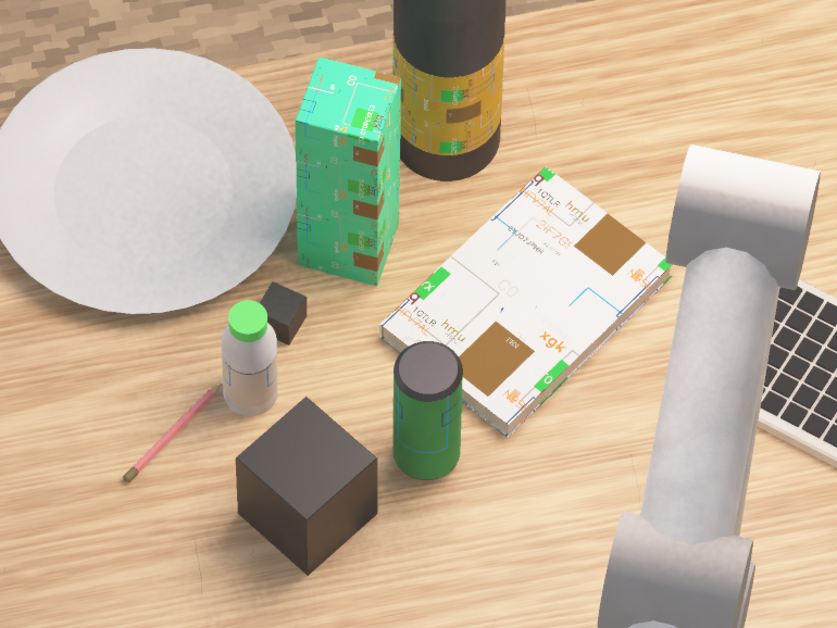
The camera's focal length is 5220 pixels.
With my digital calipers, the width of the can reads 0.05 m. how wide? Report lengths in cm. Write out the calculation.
Real size ≈ 5.0 cm (from the question)
No estimate is needed, so the answer is 5.0 cm.
